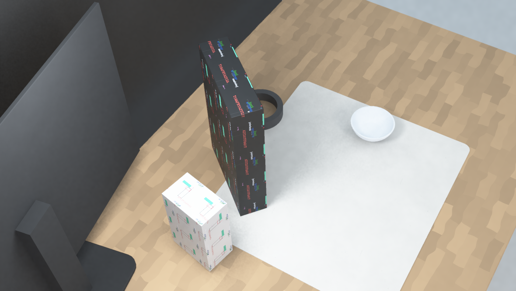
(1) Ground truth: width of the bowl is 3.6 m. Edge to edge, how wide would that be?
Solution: That 3.6 m doesn't fit this picture. I'd estimate 3.6 in.
